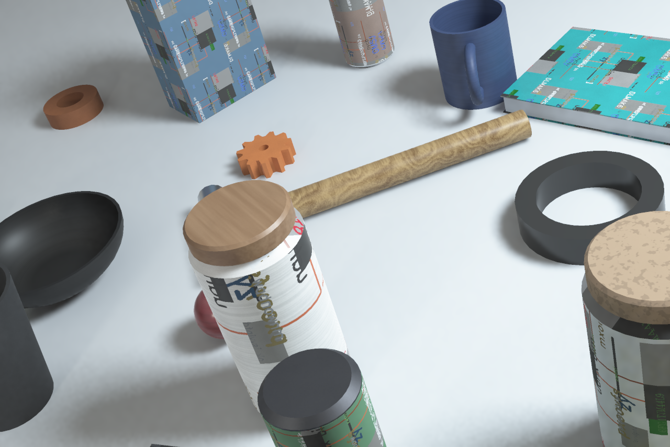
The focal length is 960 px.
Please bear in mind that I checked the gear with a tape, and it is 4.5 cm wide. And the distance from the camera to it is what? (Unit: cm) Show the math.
Real span = 4.5 cm, as given
Endpoints: (239, 164), (293, 146)
Apparent span = √((293 - 239)² + (164 - 146)²) = 57 px
Depth = focal length · real span / apparent span = 960 · 4.5 / 57 = 75.8 cm
